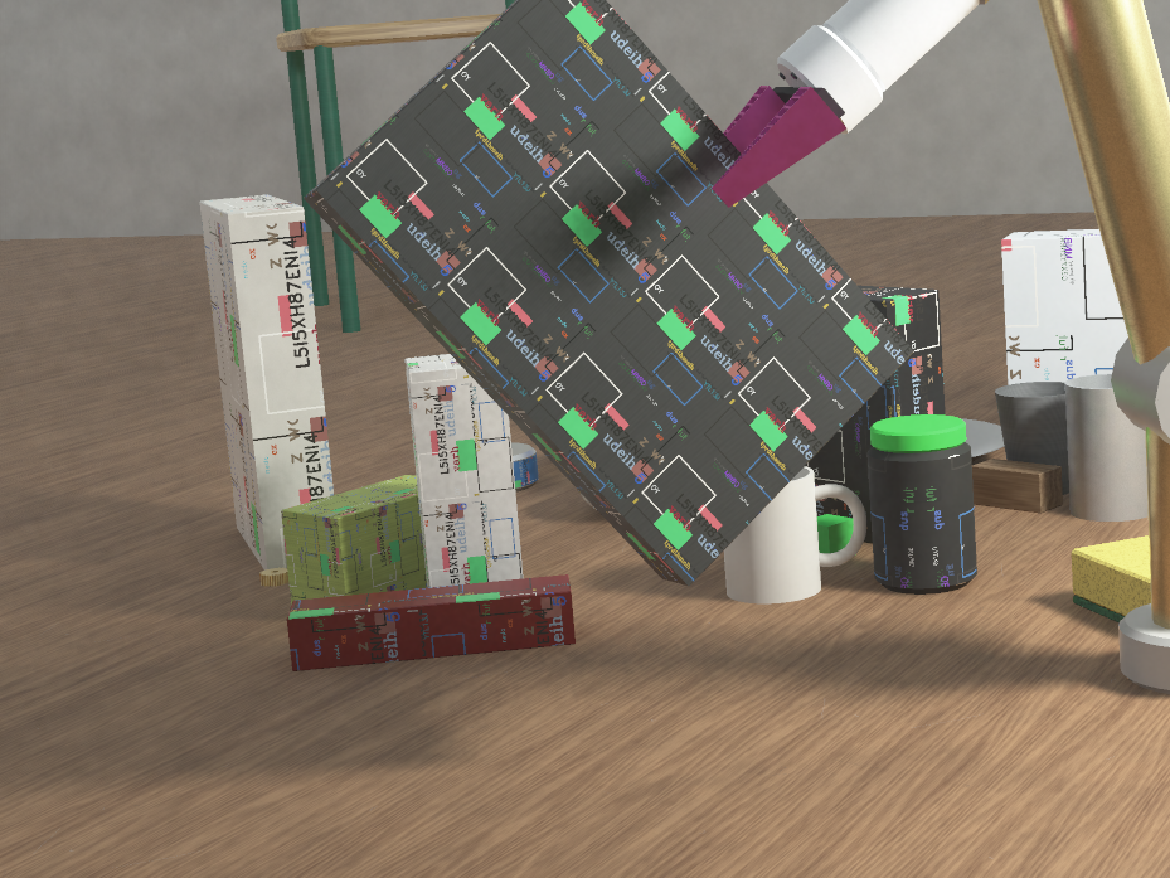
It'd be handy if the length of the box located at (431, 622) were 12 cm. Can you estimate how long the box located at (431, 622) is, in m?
approx. 0.2 m
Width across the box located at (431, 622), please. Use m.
approx. 0.05 m
